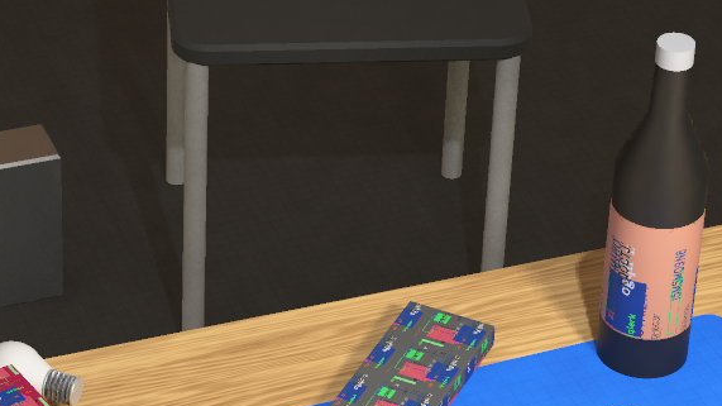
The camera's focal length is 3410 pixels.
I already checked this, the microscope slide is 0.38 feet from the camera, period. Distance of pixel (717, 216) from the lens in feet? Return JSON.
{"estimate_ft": 15.3}
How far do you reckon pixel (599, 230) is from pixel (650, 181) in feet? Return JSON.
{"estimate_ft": 6.3}
